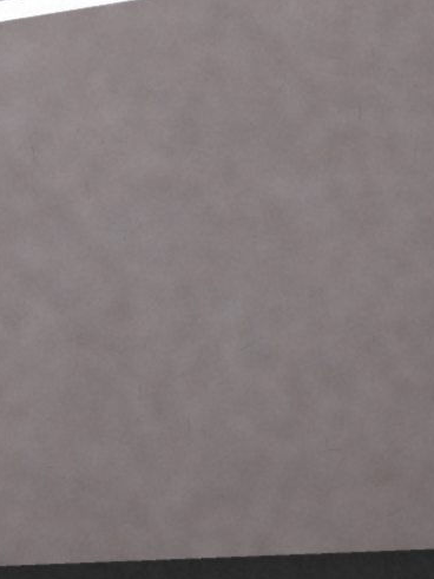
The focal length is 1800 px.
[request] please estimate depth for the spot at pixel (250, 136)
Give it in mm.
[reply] 377
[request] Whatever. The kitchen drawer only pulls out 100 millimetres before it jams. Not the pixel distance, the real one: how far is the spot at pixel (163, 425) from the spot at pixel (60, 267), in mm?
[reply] 54
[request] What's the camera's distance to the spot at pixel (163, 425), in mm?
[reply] 444
